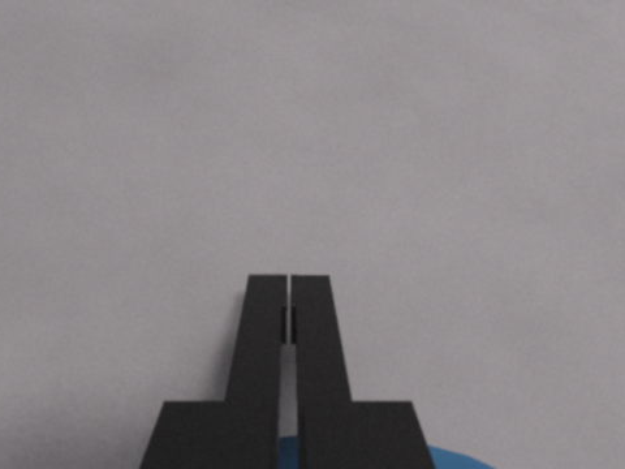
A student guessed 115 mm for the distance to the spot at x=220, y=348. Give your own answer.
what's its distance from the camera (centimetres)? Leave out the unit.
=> 14.3
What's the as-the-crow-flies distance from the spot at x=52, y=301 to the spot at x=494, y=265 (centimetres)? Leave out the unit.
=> 15.8
